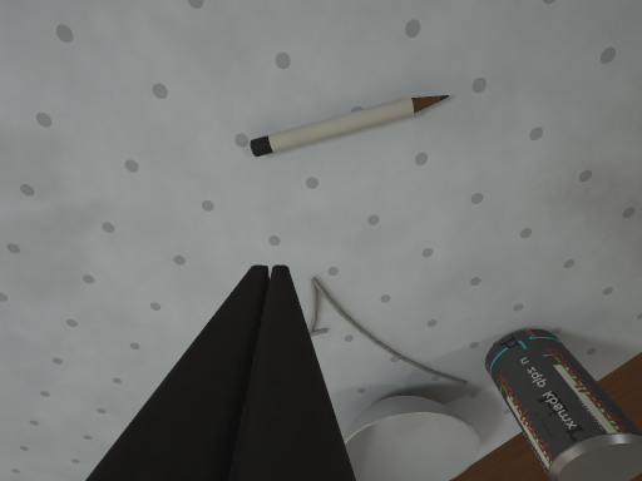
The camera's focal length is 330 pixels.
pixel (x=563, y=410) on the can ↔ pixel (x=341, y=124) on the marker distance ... 0.27 m
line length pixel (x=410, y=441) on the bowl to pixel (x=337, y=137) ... 0.369 m
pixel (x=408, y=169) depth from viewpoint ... 0.239 m
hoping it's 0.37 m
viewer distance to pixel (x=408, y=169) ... 0.239 m
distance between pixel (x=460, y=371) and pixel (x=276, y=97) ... 0.323 m
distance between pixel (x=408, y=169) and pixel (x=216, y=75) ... 0.144 m
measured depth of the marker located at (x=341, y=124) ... 0.211 m
